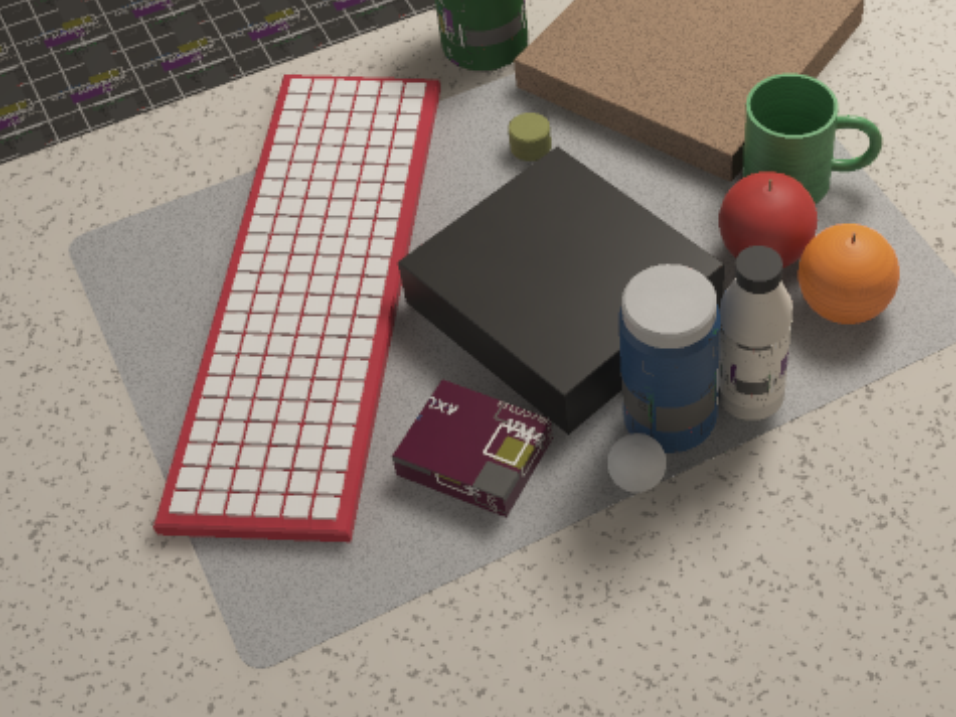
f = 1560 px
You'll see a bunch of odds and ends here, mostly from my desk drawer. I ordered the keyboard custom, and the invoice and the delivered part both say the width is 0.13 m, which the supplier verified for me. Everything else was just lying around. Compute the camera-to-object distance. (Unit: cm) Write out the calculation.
Actual span = 13.0 cm (given)
Opposite edges: (223, 292), (392, 326)
Apparent span = sqrt((392 - 223)**2 + (326 - 292)**2) = 172 px
Depth = focal length * actual span / apparent span = 1560 * 13.0 / 172 = 117.9 cm
